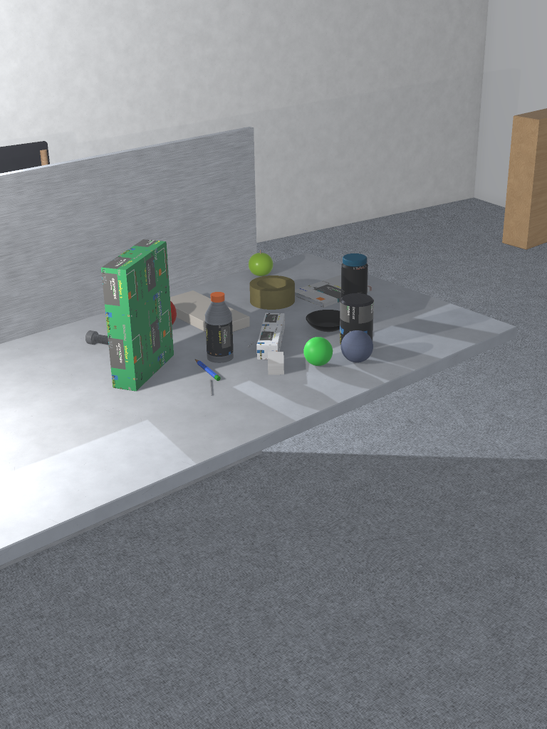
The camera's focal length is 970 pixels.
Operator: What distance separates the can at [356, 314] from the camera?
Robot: 211 centimetres
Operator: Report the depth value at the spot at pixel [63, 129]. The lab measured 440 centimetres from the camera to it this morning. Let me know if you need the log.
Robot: 440 centimetres
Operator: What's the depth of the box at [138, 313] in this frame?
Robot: 190 centimetres
